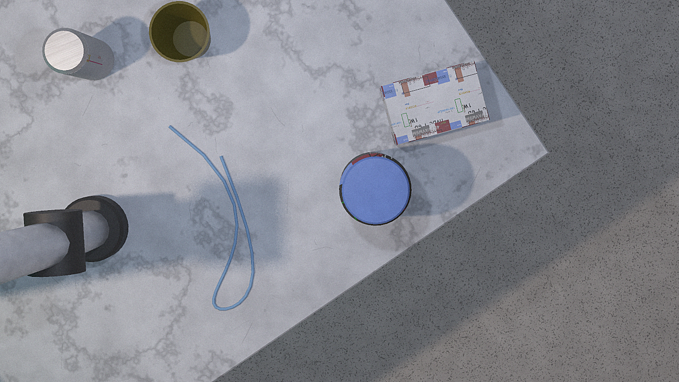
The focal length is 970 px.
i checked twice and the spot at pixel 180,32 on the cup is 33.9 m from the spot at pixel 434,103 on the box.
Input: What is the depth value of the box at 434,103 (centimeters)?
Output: approx. 117.4 centimetres
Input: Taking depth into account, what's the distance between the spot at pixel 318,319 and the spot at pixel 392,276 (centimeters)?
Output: approx. 19.3 centimetres
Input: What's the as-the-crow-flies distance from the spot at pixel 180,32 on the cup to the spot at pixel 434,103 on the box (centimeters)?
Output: It looks closer to 33.9 centimetres, so I'd double-check that 33.9 m.
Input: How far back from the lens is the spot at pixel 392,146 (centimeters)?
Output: approx. 124.6 centimetres
